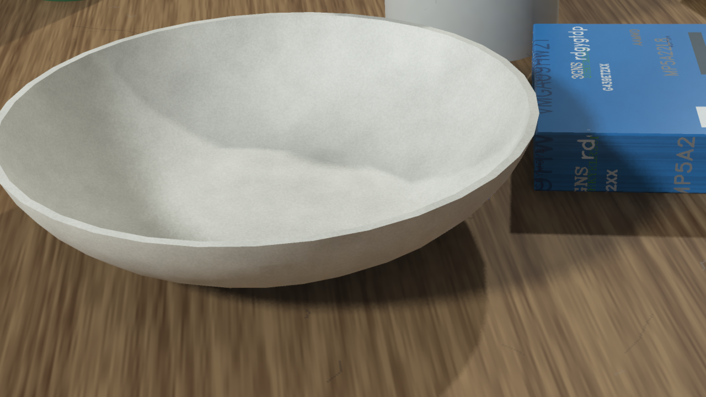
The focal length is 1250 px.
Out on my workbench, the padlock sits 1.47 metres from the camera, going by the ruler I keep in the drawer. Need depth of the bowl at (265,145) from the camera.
0.48 metres

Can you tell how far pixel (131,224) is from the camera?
0.43 metres

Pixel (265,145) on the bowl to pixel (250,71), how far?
0.04 metres

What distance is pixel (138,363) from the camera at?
0.37 metres

